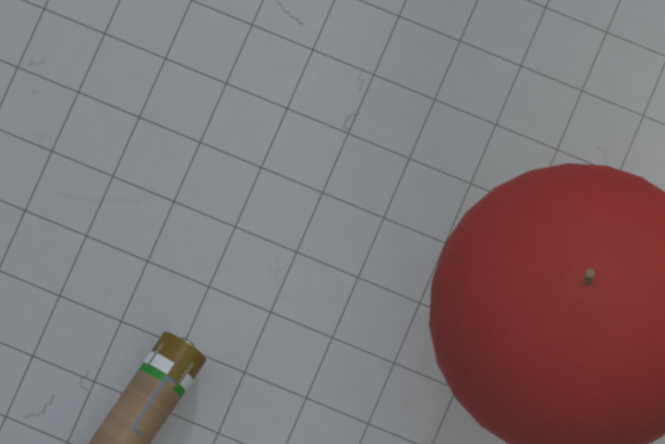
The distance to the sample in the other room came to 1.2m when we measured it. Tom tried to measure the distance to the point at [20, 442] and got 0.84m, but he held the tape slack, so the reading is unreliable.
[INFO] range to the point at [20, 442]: 1.3m
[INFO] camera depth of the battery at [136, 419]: 1.29m
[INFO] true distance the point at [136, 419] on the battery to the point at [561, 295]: 0.13m
